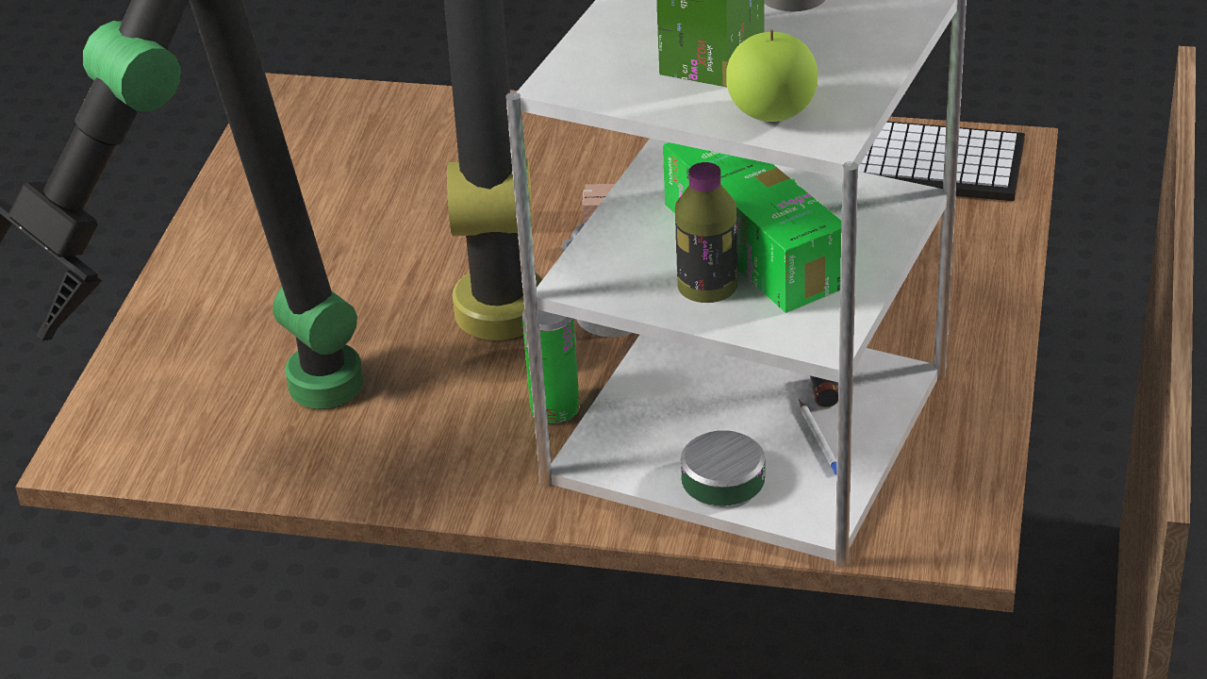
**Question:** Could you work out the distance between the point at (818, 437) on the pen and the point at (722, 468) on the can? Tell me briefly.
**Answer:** Roughly 0.13 metres in a straight line.

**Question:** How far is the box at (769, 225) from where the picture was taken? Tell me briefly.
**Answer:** 2.21 metres or so.

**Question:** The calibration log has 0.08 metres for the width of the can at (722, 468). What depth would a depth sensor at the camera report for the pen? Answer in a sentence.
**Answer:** That's 2.33 metres.

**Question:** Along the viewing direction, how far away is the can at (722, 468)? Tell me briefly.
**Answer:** Depth: 2.26 metres.

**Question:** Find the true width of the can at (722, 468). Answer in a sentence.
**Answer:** The stated value is 0.08 metres.

